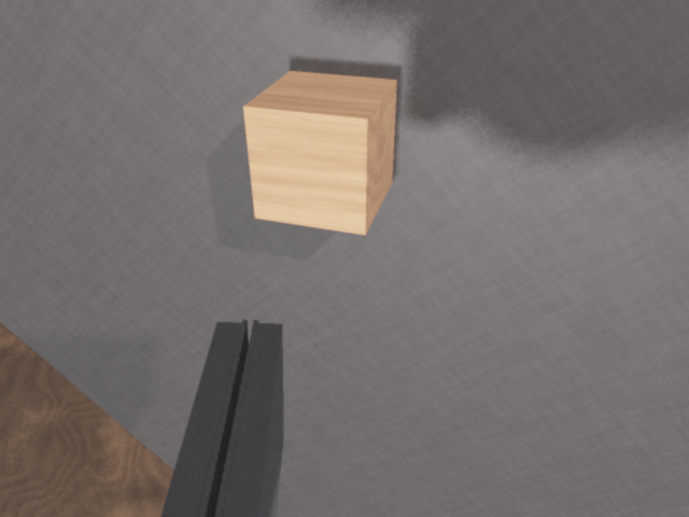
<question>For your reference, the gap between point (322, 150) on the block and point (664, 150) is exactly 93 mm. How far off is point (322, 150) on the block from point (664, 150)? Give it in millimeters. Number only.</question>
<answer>93</answer>
